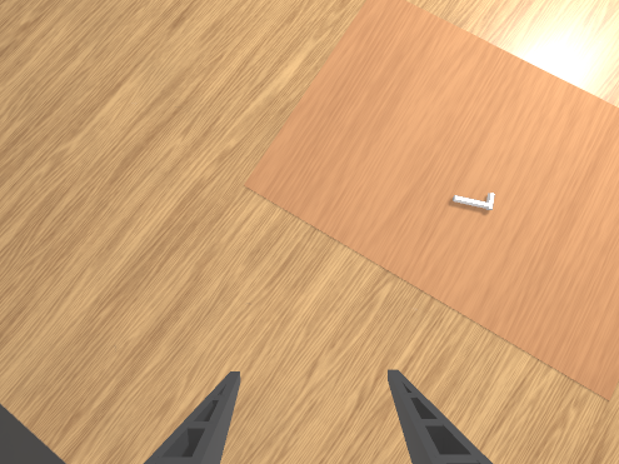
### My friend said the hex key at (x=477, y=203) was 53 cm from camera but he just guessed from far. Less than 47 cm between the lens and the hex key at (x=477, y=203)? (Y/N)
Y.

